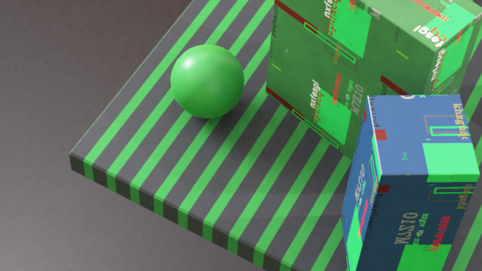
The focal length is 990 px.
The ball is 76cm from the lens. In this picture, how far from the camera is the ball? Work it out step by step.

Distance from the camera = 76.0 cm (your figure)
Answer: 76.0 cm
